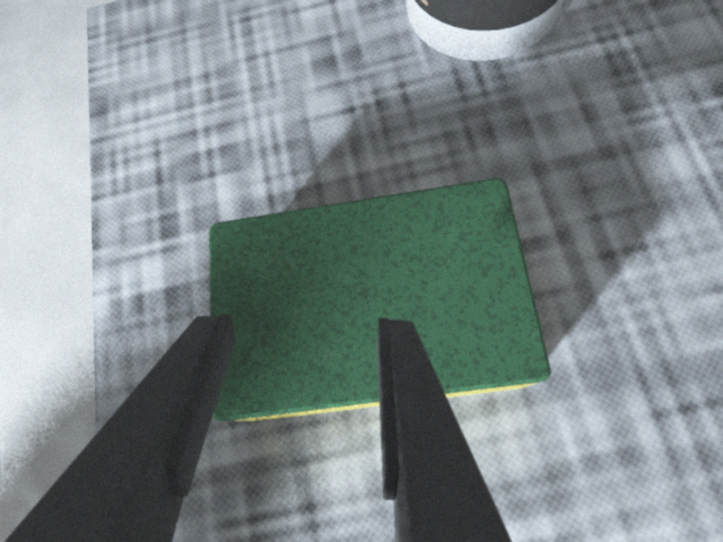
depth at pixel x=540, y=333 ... 122 millimeters
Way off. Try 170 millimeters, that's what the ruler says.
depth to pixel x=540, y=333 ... 170 millimeters
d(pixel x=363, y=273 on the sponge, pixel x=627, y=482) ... 136 millimeters
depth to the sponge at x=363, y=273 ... 184 millimeters
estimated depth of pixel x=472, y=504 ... 86 millimeters
